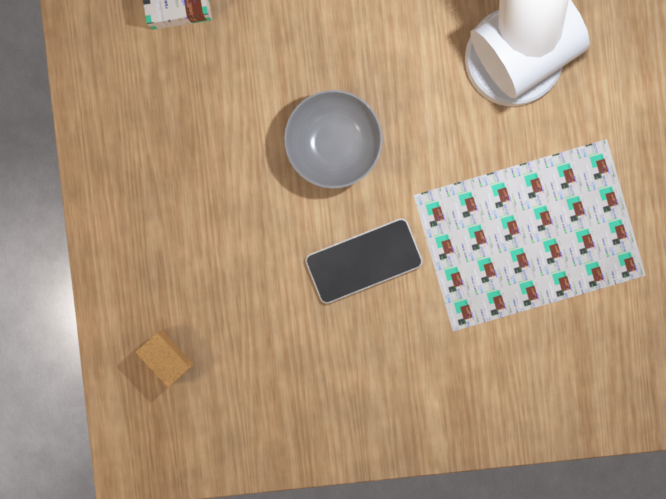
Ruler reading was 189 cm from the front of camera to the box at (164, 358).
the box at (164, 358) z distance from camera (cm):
189
